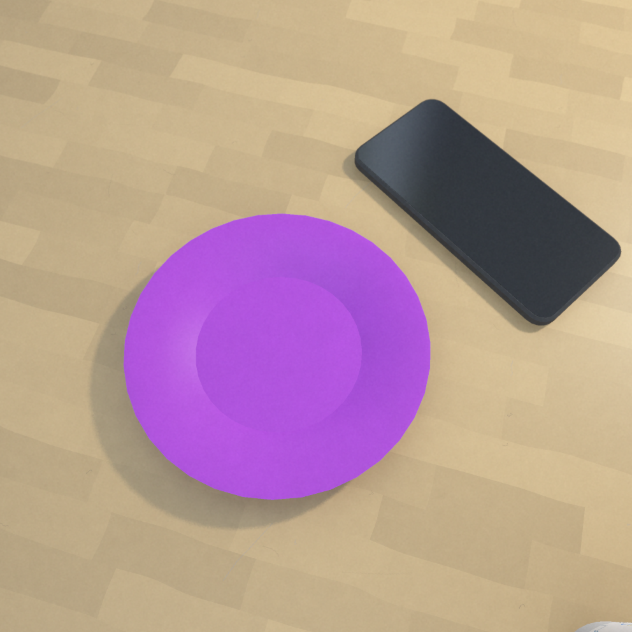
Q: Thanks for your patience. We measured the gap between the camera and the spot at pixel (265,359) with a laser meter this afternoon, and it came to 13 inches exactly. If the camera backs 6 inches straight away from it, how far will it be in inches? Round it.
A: That comes to 19 inches.
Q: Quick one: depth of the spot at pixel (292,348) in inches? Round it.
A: The depth is 13 inches.
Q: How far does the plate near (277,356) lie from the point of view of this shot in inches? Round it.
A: The camera is 13 inches from the plate near (277,356).
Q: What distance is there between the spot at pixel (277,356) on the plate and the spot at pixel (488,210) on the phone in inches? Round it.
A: I get 6 inches.
